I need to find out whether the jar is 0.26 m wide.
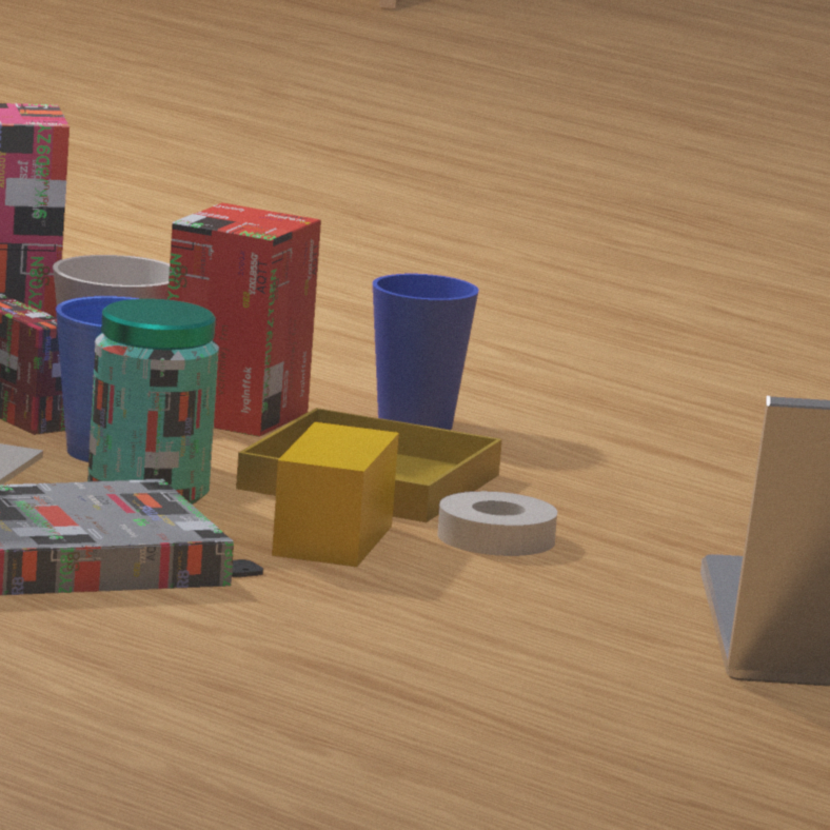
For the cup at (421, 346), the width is 0.06 m.
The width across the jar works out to 0.07 m.
